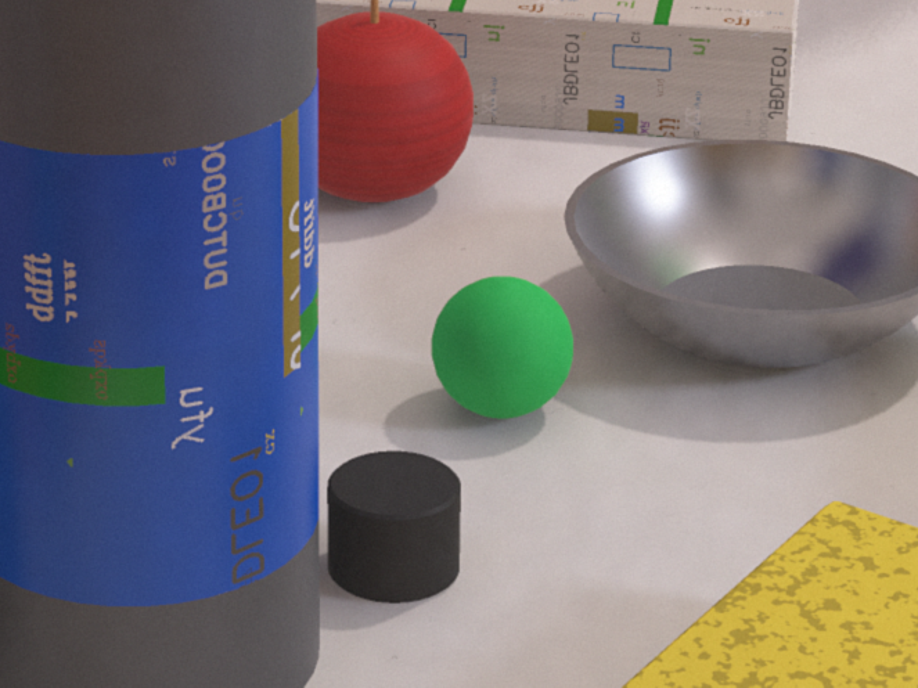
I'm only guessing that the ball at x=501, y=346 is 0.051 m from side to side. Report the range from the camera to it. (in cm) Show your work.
Actual span ~ 3.9 cm
Endpoints: (431, 346), (572, 346)
Apparent span = 572 - 431 = 141 px
Focal length ~ 3200 px
Distance from the camera = focal length * actual span / apparent span = 3200 * 3.9 / 141 = 88.5 cm
